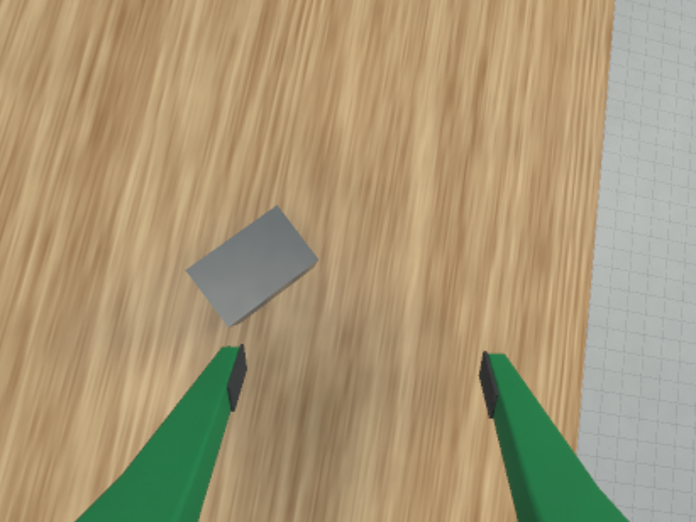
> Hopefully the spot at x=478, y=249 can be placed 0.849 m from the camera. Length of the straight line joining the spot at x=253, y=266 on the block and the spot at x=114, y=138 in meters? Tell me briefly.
0.153 m or so.
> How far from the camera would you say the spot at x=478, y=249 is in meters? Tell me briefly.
Close to 0.369 m.
